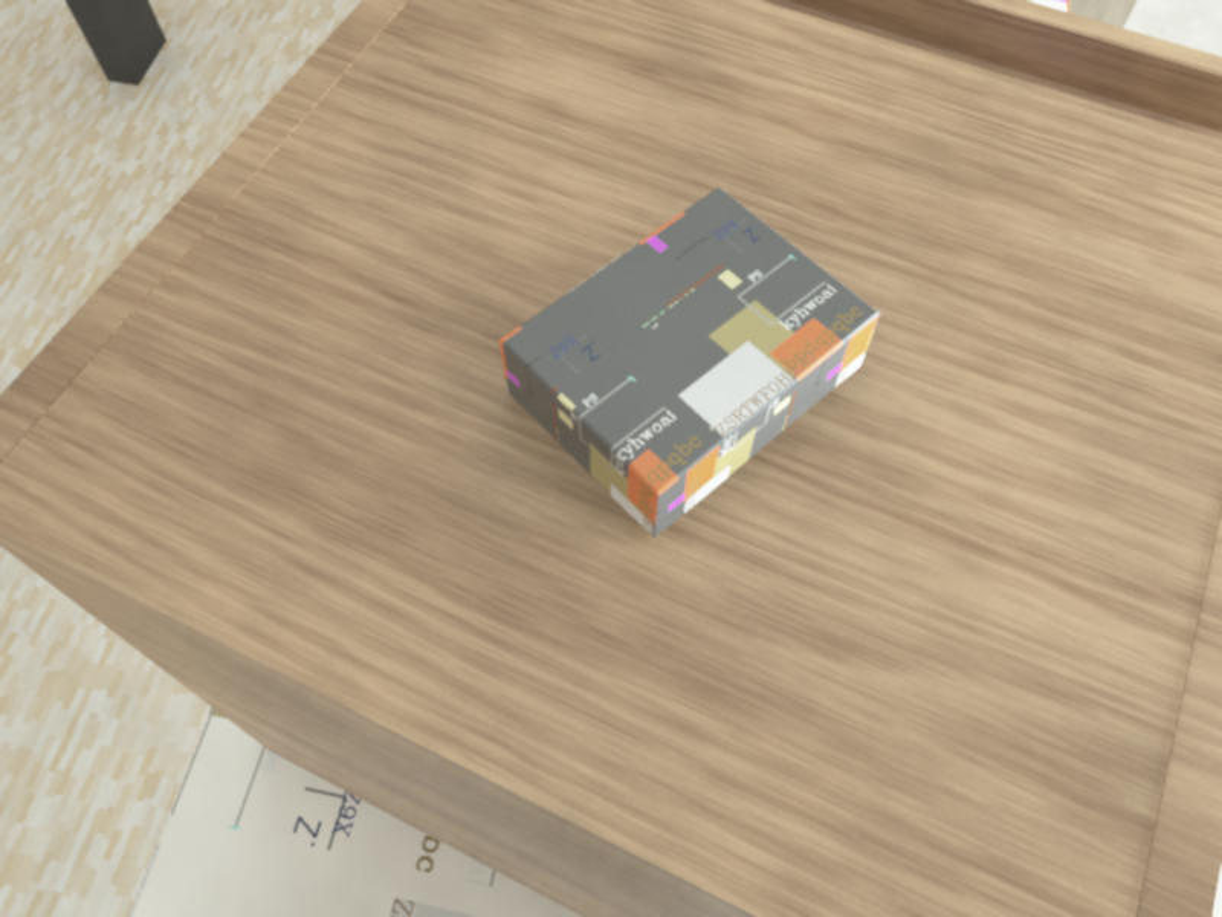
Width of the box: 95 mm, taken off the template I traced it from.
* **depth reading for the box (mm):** 292
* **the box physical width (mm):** 95
